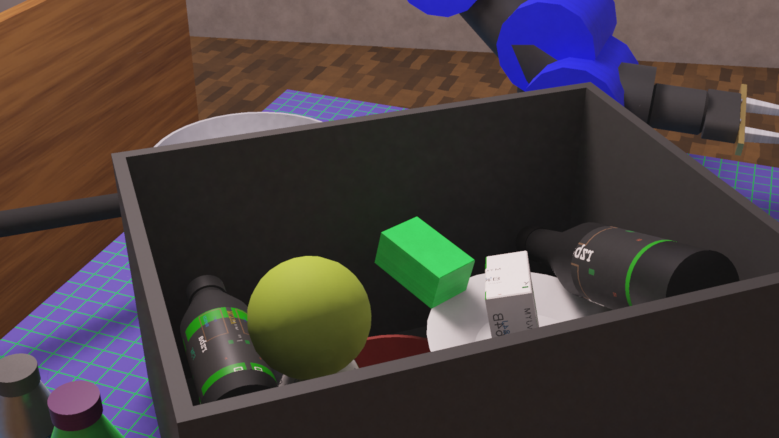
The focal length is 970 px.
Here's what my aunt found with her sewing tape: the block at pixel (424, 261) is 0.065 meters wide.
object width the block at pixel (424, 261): 0.065 meters
